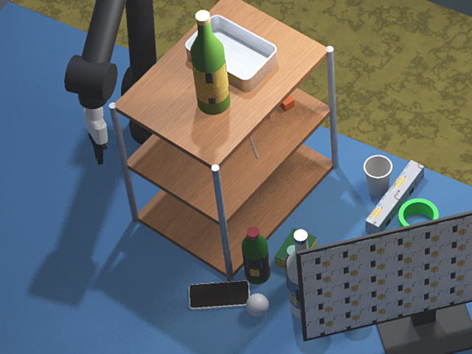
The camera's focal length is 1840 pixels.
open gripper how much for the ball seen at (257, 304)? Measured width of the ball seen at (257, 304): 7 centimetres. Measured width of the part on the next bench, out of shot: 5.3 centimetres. 7 centimetres
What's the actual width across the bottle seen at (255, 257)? 8 centimetres
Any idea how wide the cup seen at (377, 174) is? 8 centimetres
